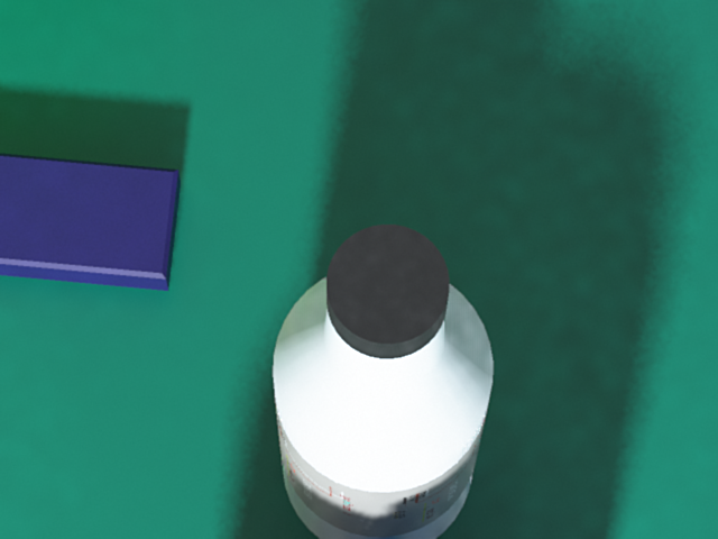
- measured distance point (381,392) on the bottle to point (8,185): 22.3 cm
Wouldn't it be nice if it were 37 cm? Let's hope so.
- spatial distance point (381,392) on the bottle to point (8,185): 22.3 cm
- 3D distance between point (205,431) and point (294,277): 5.7 cm
